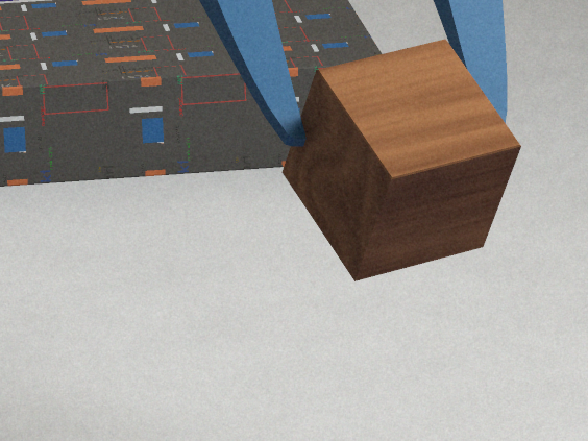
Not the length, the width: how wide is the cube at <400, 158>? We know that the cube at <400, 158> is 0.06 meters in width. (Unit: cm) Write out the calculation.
Physical size = 6.0 cm (from the question)
There's nothing to calculate: the width is 6.0 cm.
